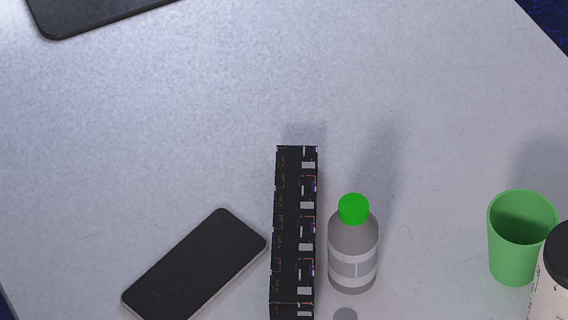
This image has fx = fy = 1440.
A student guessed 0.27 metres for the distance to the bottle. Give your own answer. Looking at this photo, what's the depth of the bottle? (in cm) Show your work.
Physical size: about 4.9 cm
Opposite edges: (327, 243), (377, 243)
Size in the image = 377 - 327 = 50 px
Depth = focal length * physical size / size in the image = 1440 * 4.9 / 50 = 141.1 cm
